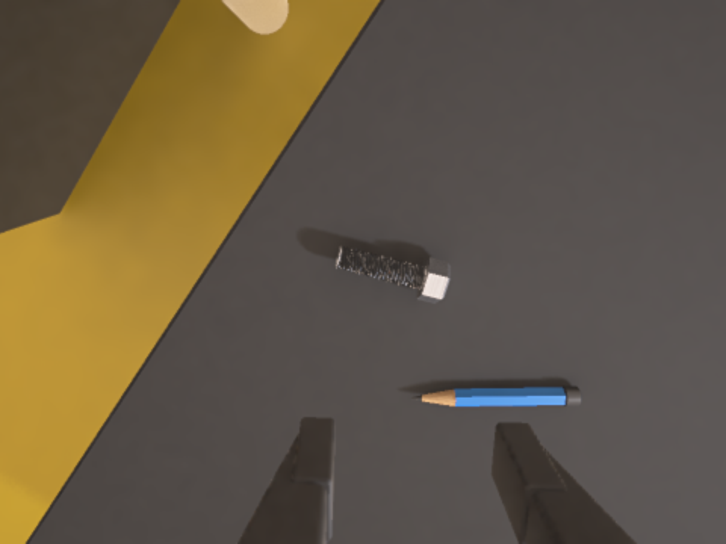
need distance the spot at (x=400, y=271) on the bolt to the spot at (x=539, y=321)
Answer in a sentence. They're about 79 millimetres apart.
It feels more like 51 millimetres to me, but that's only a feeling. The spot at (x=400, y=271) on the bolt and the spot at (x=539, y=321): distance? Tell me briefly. 79 millimetres or so.
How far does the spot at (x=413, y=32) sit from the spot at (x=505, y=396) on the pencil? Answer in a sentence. I get 181 millimetres.
